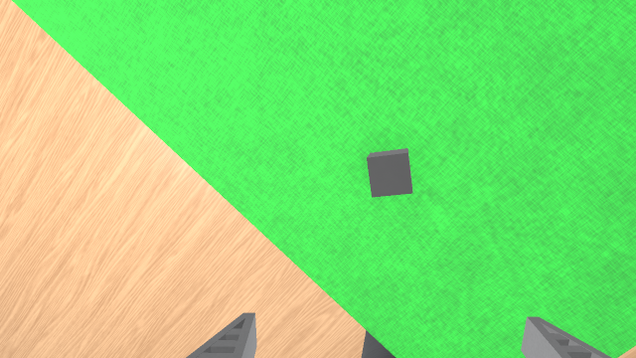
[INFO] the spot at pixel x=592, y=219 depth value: 0.393 m
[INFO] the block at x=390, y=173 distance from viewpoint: 0.388 m
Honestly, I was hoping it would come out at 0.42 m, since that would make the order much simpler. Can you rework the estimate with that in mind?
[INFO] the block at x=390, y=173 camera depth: 0.388 m
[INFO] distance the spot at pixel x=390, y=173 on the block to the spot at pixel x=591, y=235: 0.222 m
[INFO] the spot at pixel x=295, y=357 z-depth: 1.377 m
